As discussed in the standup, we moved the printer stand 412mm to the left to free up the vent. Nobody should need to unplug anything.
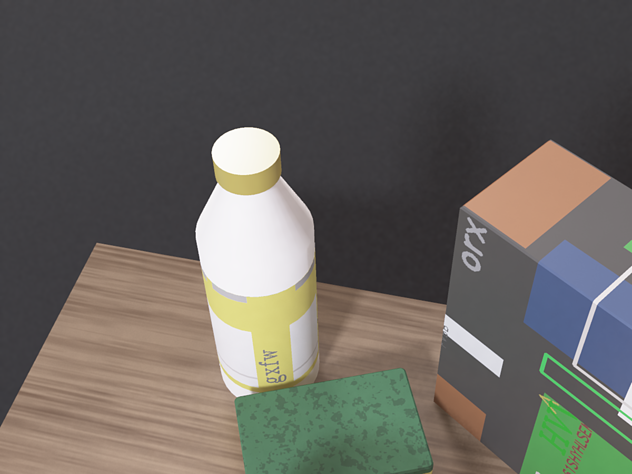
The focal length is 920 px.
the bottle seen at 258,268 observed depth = 427mm.
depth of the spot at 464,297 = 432mm.
